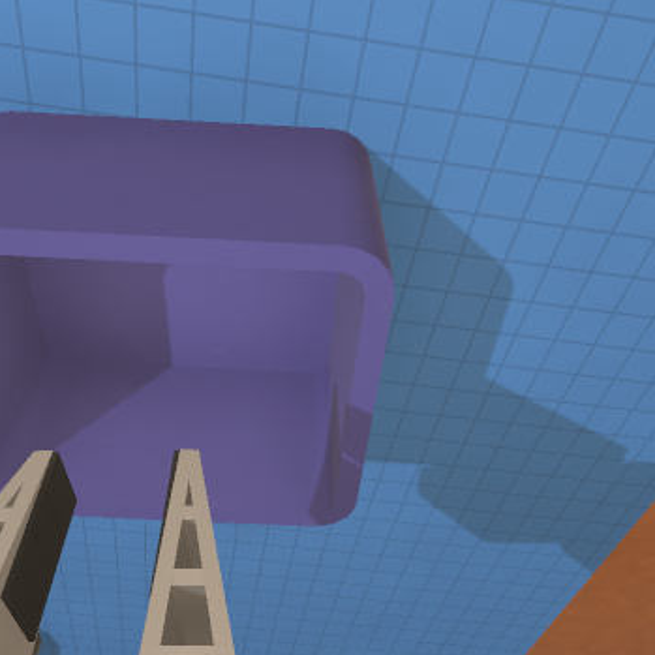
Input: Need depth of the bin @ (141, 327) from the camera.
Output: 25.4 centimetres
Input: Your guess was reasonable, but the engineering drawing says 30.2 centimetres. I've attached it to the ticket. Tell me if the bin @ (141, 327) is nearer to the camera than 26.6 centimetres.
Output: nope
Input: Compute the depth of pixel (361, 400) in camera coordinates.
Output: 21.5 centimetres
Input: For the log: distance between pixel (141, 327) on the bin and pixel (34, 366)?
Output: 5.5 centimetres
